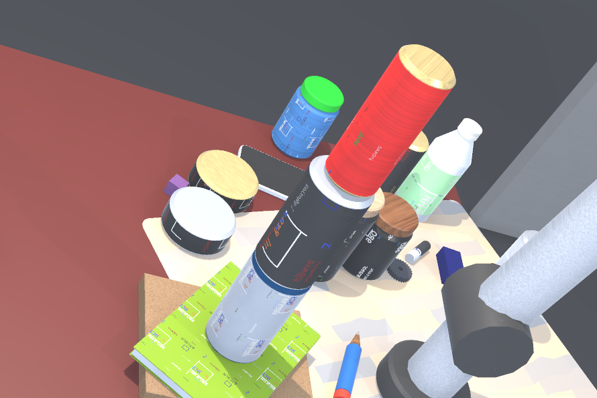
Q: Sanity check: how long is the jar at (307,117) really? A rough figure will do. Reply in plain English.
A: Around 0.11 m, longest side.
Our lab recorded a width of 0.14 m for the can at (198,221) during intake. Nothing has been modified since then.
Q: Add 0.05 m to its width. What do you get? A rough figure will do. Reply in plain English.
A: It works out to 0.19 m.
